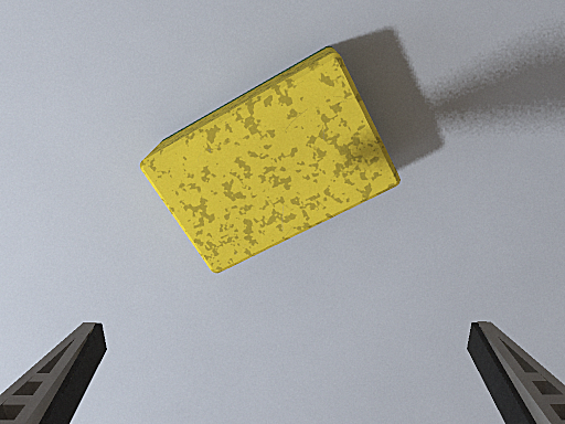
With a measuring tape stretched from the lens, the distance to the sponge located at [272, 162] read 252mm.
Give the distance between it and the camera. 252mm.
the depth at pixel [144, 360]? 363mm.
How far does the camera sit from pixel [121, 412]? 384mm.
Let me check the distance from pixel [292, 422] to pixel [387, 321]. 117mm.
